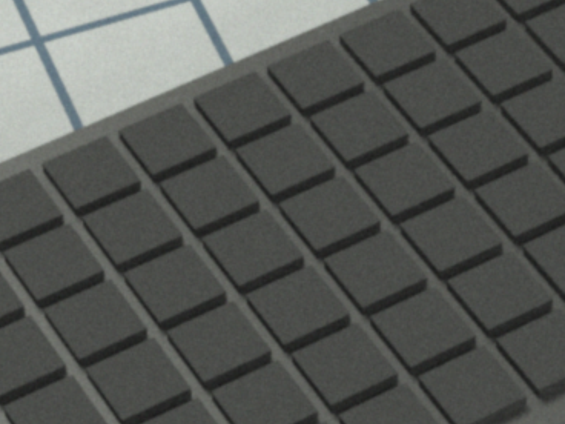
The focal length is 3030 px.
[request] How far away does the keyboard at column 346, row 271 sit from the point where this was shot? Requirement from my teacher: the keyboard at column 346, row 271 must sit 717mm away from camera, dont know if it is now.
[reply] 640mm
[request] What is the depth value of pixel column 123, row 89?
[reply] 703mm
